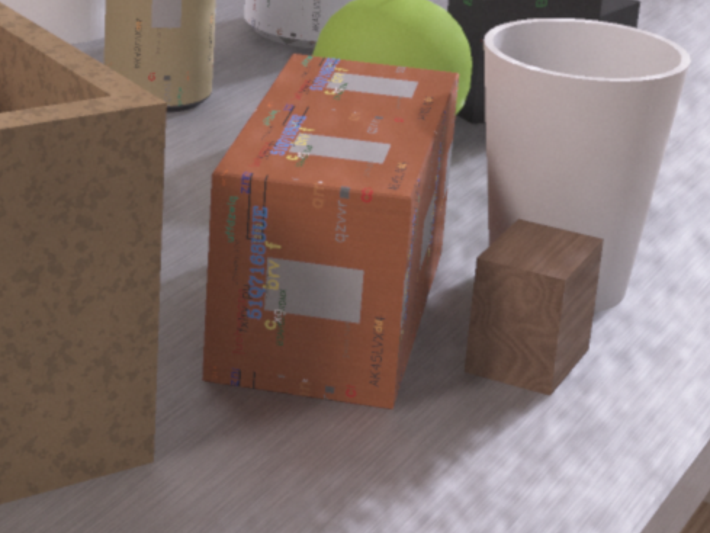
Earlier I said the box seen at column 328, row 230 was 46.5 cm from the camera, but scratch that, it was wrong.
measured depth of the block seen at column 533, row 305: 62.9 cm.
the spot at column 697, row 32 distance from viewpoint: 106 cm.
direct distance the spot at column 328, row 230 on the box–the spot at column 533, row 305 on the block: 8 cm.
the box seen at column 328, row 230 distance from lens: 59.8 cm.
